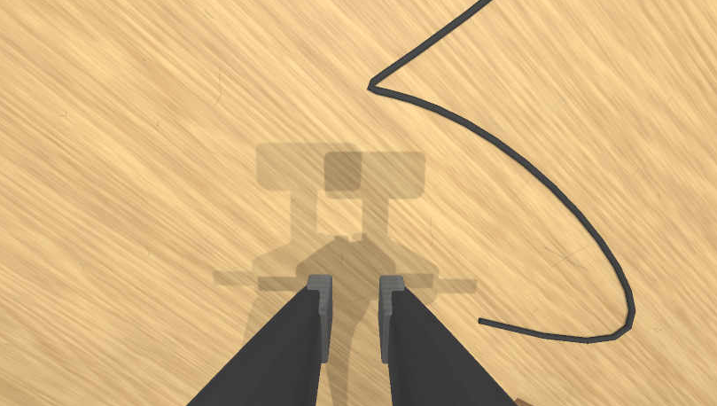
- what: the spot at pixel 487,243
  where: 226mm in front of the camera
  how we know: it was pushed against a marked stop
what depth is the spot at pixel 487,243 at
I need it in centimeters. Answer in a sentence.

You said it's 22.6 centimeters.

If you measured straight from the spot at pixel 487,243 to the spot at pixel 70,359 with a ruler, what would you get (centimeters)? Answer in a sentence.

I get 30.4 centimeters.

